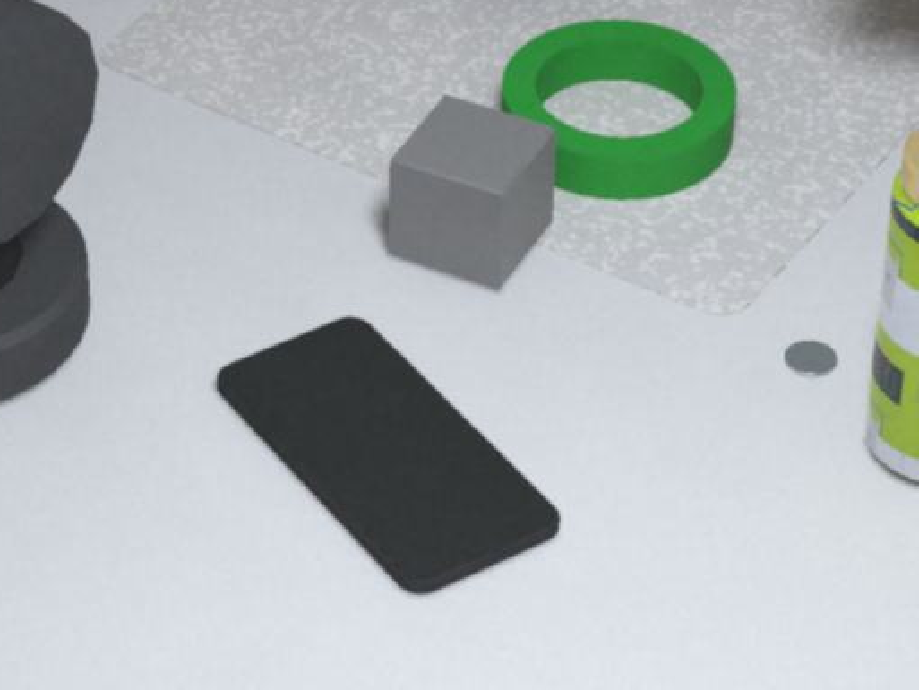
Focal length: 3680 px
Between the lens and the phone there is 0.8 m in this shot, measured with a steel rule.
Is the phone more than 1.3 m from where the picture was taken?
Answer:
no
